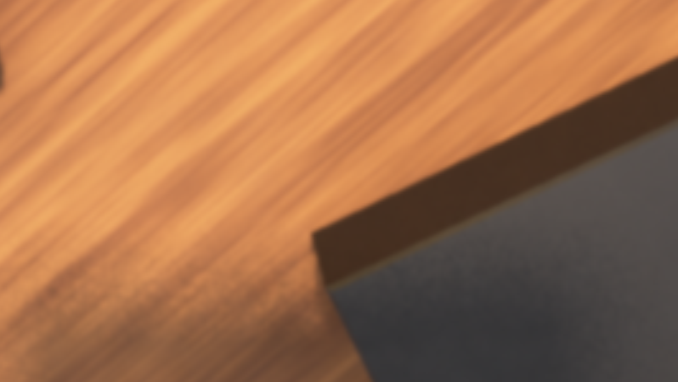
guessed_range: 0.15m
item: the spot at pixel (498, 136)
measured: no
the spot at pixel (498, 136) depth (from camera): 0.19m
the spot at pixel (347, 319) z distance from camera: 0.16m
